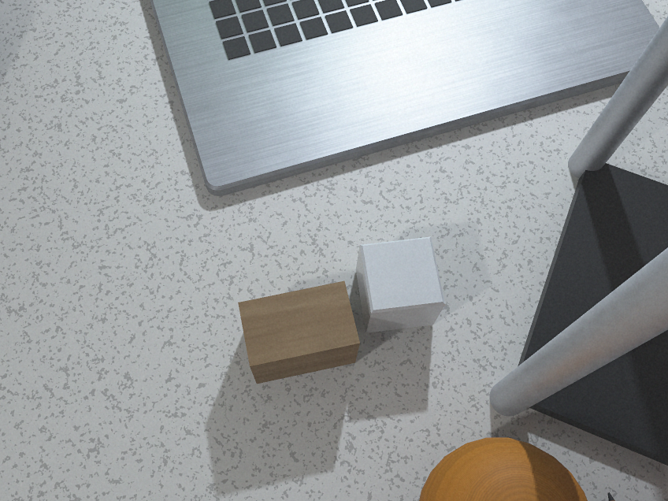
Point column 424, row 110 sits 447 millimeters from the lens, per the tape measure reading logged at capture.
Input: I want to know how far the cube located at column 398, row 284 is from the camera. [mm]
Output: 365
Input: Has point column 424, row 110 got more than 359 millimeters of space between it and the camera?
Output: yep
